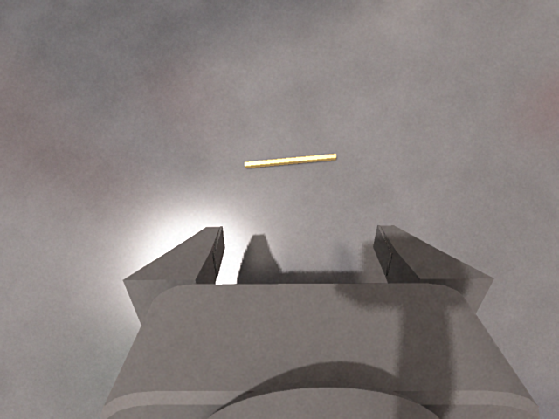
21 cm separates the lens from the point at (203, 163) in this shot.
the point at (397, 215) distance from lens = 20 cm.
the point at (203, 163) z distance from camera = 21 cm.
